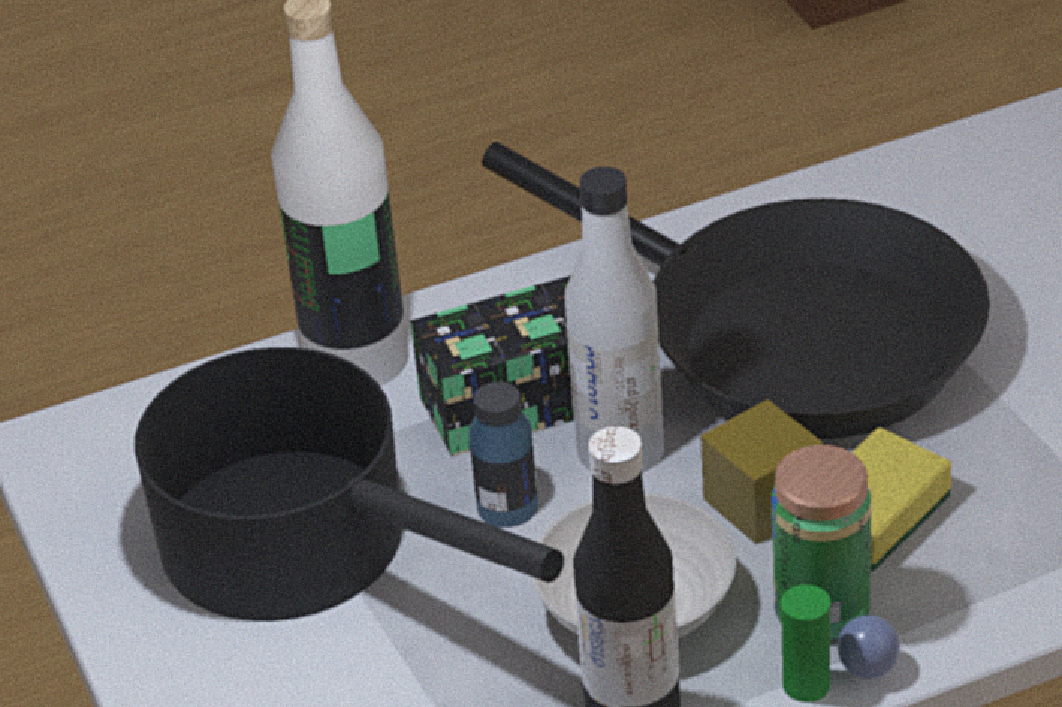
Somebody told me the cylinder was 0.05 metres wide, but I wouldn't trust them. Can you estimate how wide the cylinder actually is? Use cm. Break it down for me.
Depth ≈ 188.3 cm
Opposite edges: (783, 643), (829, 643)
Size in the image = 829 - 783 = 46 px
Focal length ≈ 3040 px
Actual size = depth · size in the image / focal length = 188.3 · 46 / 3040 = 2.8 cm
